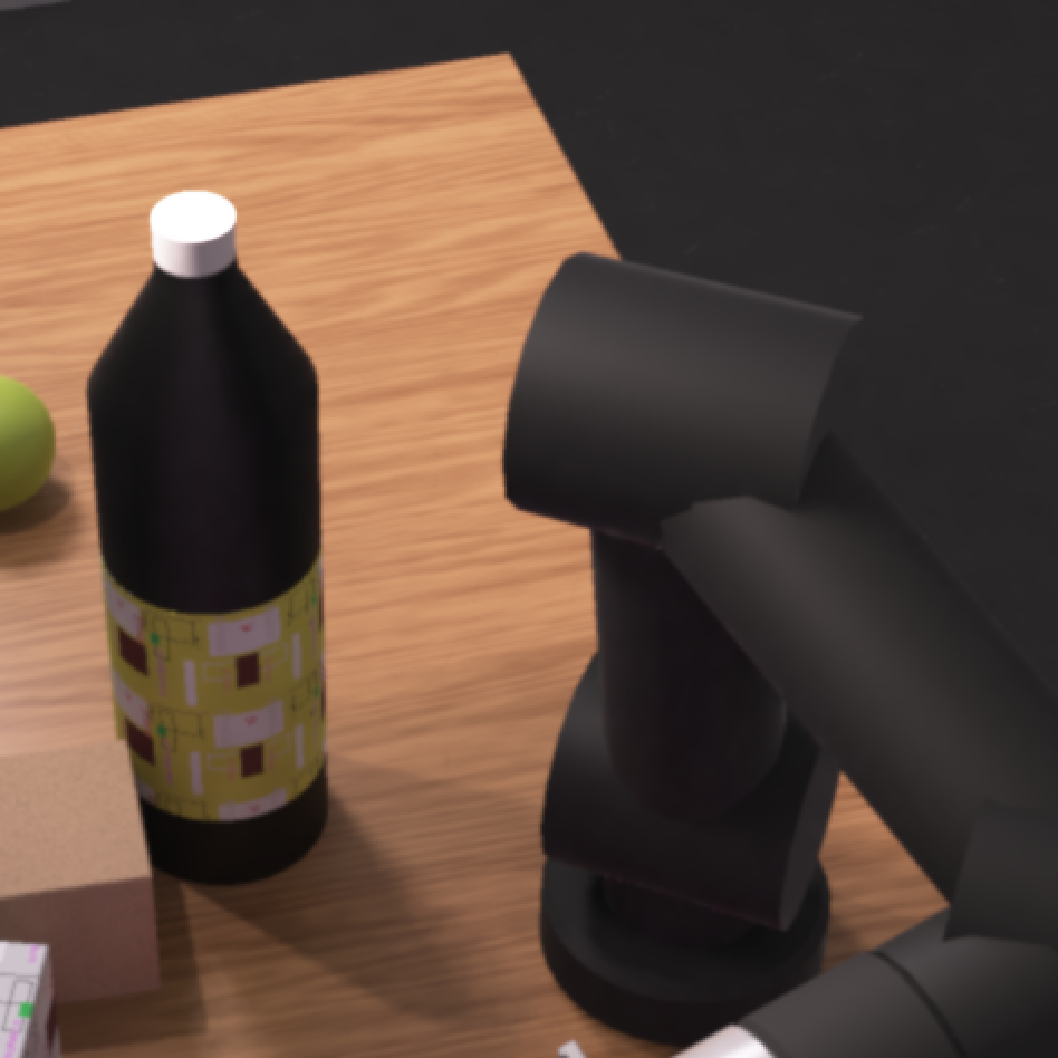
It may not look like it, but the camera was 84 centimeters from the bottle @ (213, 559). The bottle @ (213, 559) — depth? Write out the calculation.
Depth ≈ 84.0 cm, as given
So the depth is 84.0 cm.
